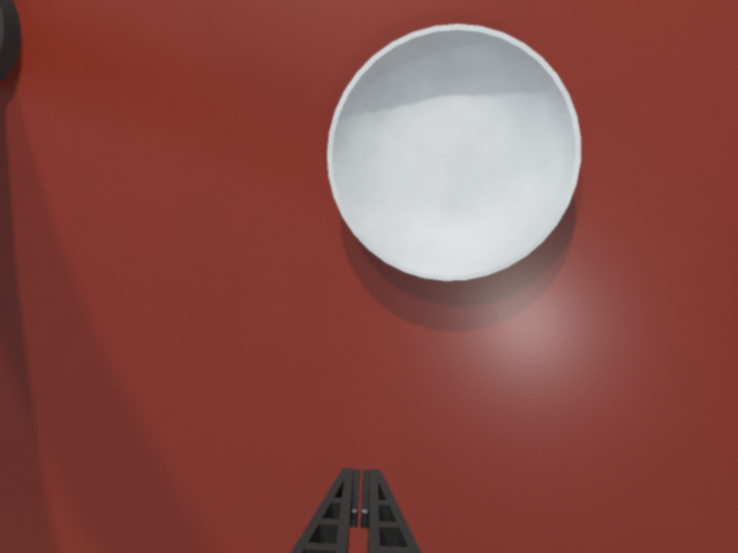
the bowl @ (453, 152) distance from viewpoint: 393 millimetres
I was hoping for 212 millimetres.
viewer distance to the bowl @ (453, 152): 393 millimetres
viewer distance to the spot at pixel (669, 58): 371 millimetres
